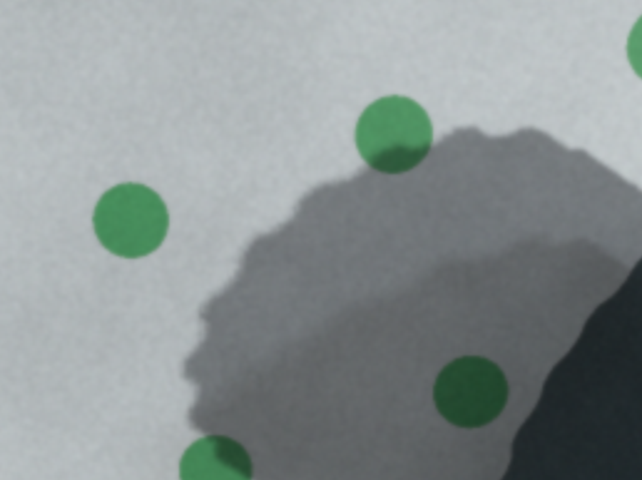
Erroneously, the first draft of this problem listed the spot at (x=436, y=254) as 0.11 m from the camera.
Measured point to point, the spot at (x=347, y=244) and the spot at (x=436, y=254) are 0.008 m apart.
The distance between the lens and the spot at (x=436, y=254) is 0.112 m.
